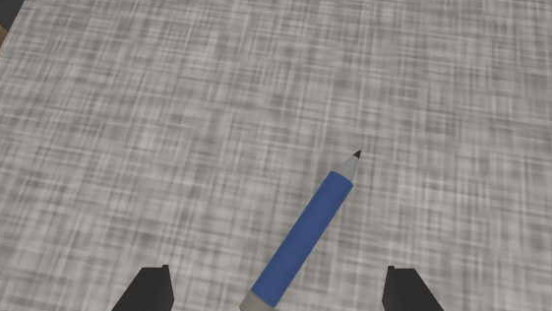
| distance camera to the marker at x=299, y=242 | 20.8 cm |
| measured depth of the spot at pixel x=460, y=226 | 22.3 cm |
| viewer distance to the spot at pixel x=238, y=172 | 24.2 cm |
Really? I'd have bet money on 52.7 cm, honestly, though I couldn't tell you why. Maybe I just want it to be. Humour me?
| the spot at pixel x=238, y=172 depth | 24.2 cm |
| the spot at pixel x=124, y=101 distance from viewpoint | 26.5 cm |
